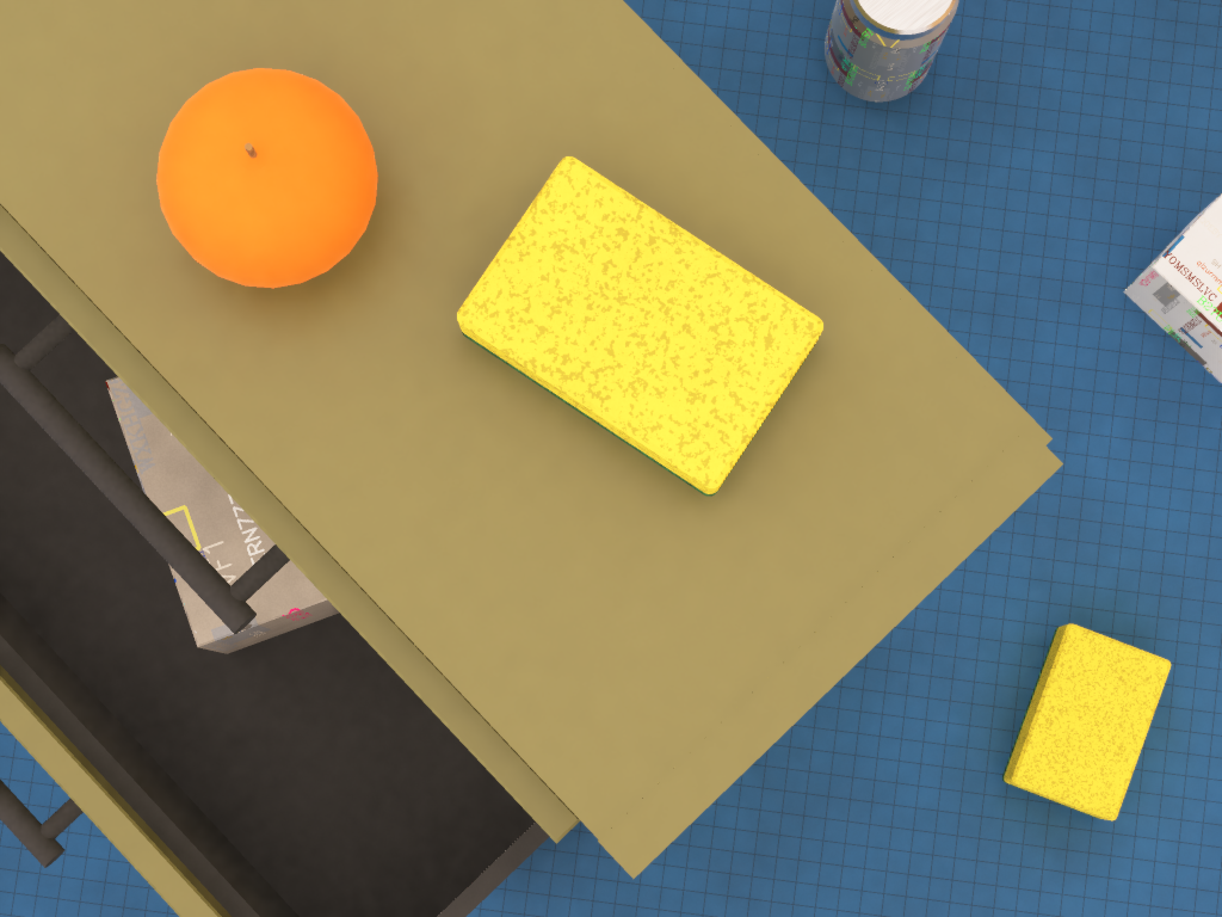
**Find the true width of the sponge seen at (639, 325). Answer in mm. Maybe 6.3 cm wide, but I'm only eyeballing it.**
about 70 mm

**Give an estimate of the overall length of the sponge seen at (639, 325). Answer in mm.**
about 104 mm

